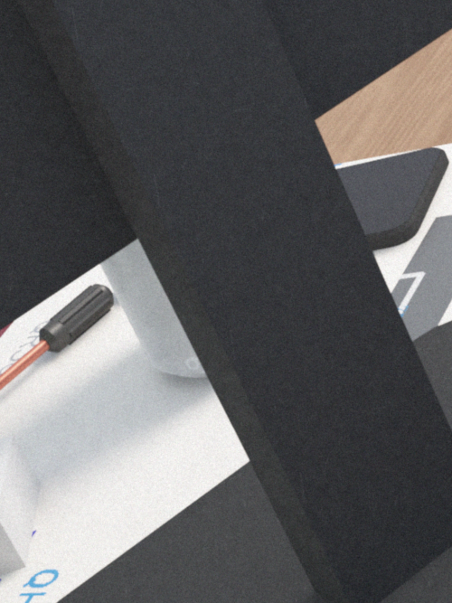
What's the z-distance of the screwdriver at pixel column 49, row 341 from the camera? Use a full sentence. The range from the camera to the screwdriver at pixel column 49, row 341 is 83.5 cm.
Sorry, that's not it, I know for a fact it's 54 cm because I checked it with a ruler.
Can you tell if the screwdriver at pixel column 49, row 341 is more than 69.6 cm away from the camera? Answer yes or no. no
